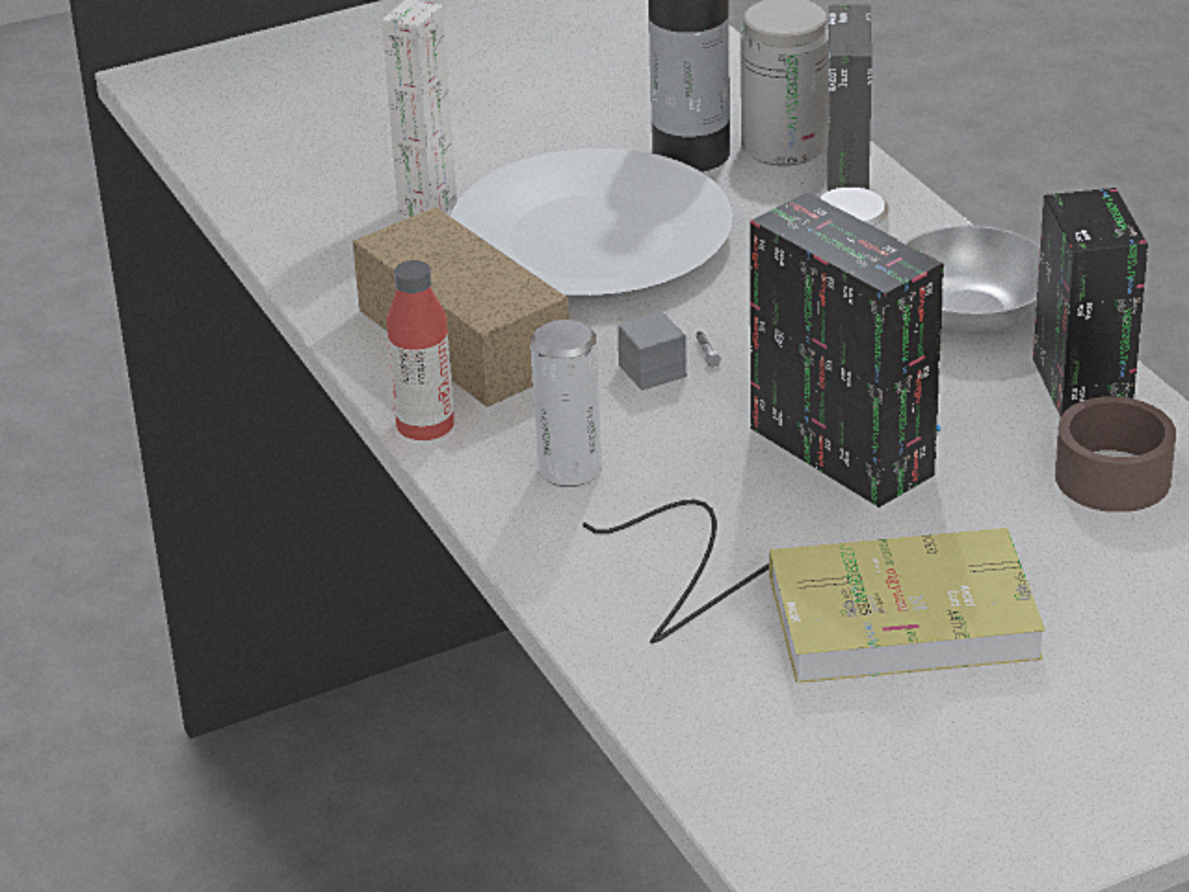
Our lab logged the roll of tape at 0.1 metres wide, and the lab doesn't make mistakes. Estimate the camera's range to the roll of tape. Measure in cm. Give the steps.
True size = 10.0 cm (as stated)
Opposite edges: (1058, 450), (1173, 458)
Size in pixels = sqrt((1173 - 1058)**2 + (458 - 450)**2) = 115 px
Focal length ~ 2840 px
Depth = focal length * true size / size in pixels = 2840 * 10.0 / 115 = 247.0 cm
